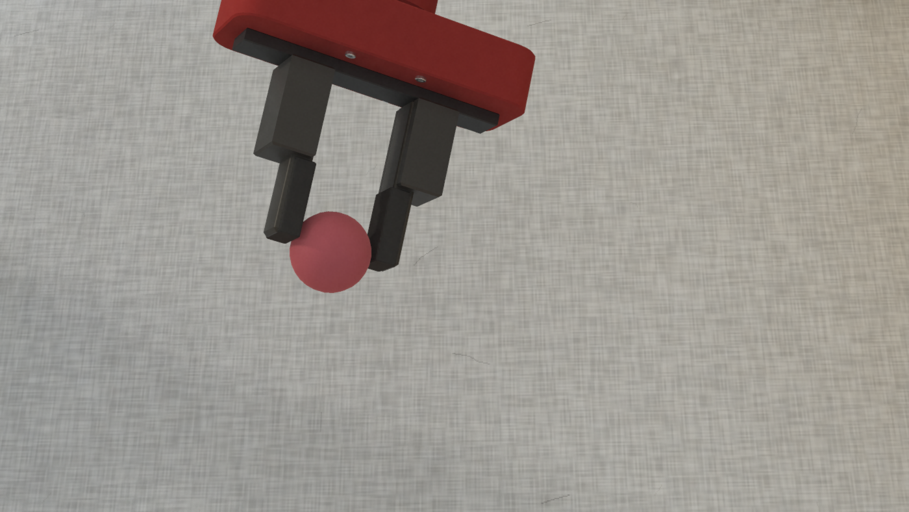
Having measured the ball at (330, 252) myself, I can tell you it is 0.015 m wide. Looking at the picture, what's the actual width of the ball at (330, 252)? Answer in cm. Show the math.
Physical size ≈ 1.5 cm (from the question)
Answer: 1.5 cm
